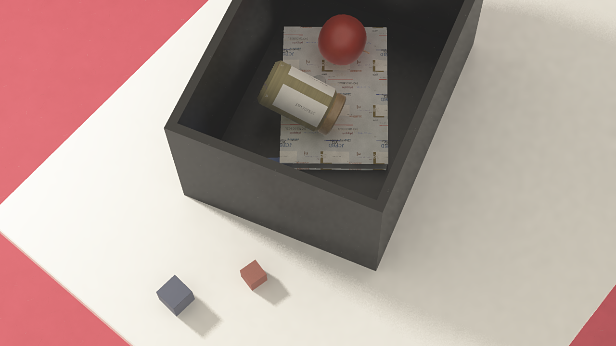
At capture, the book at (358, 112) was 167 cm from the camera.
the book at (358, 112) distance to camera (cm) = 167
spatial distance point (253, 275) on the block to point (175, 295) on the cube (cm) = 11
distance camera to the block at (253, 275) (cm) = 157
